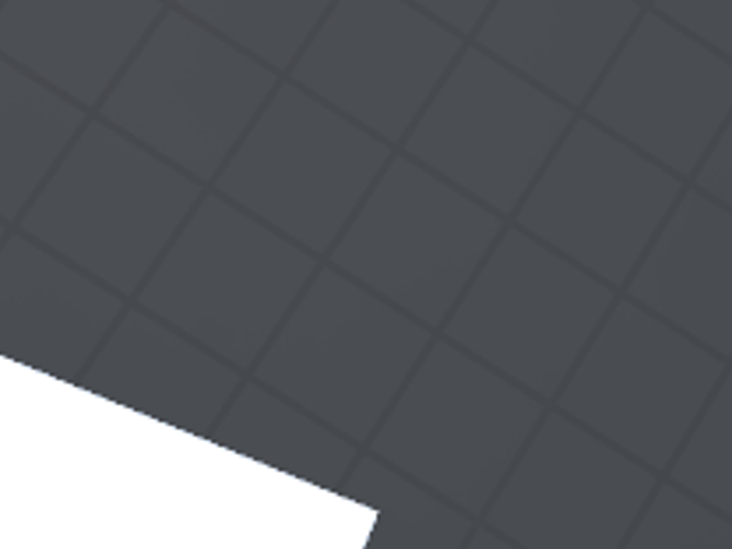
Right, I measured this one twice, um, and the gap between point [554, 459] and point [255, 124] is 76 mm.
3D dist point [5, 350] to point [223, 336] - 35 mm.
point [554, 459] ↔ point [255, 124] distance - 76 mm.
